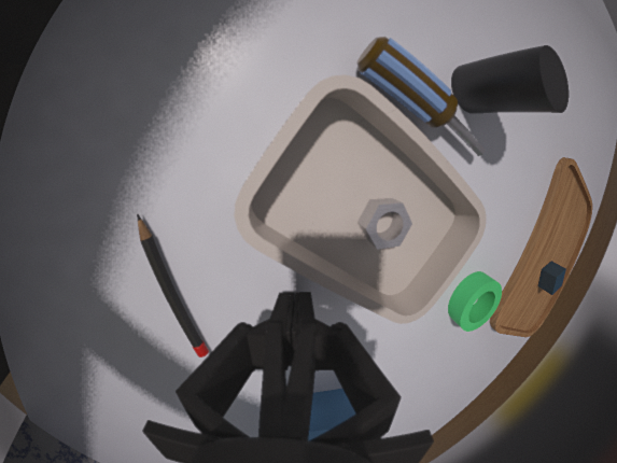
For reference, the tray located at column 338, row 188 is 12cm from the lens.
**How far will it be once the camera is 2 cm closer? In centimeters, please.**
10 cm

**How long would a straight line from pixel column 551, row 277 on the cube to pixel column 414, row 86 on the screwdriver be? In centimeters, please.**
22.9 cm

